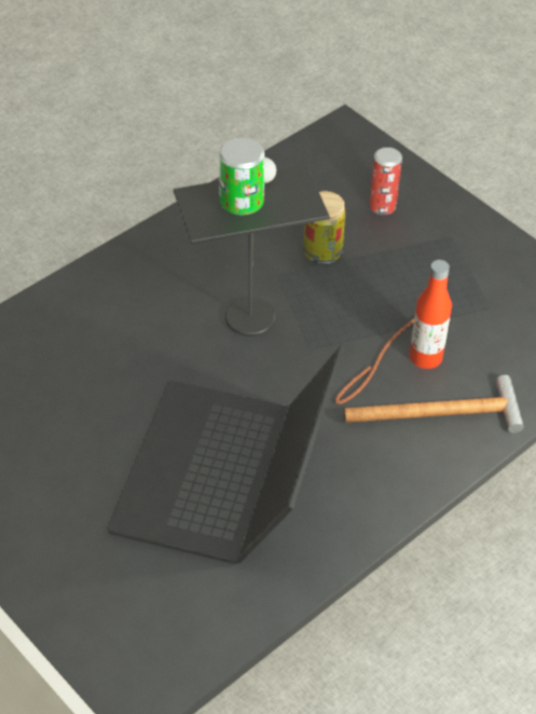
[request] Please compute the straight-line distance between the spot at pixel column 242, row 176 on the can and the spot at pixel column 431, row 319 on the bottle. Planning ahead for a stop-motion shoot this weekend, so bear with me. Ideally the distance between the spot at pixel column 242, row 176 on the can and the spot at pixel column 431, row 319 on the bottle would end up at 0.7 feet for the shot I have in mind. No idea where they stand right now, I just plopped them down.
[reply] around 1.4 feet
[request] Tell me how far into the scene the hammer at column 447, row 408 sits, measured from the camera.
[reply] around 7.8 feet
